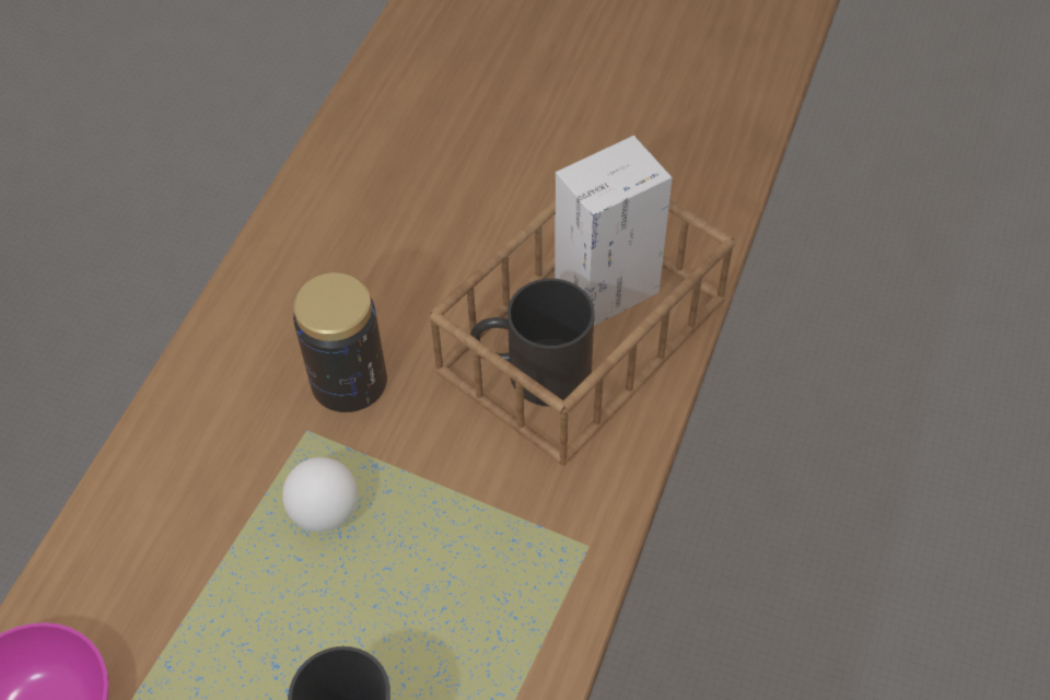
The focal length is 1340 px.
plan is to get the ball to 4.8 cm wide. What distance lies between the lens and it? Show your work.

Real span ≈ 6.4 cm
Edge pixels: (293, 521), (346, 468)
Span in pixels = sqrt((346 - 293)^2 + (521 - 468)^2) = 75 px
Distance = focal length * real span / span in pixels = 1340 * 6.4 / 75 = 114.3 cm
